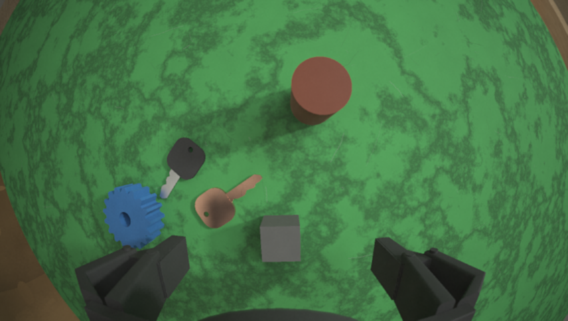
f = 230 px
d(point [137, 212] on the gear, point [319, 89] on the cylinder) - 14 centimetres
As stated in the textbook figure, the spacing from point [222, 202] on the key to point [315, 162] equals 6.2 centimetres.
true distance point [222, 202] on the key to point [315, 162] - 6.2 centimetres
